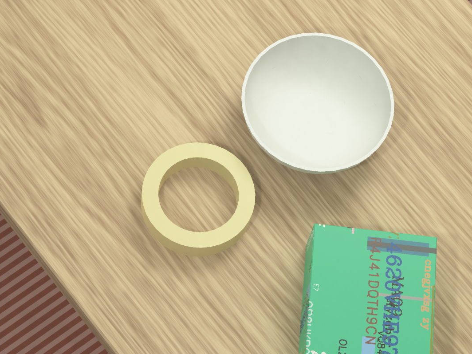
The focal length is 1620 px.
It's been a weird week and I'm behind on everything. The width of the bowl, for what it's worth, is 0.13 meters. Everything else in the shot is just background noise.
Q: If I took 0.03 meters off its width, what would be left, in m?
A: 0.1 meters
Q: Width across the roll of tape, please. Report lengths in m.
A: 0.09 meters
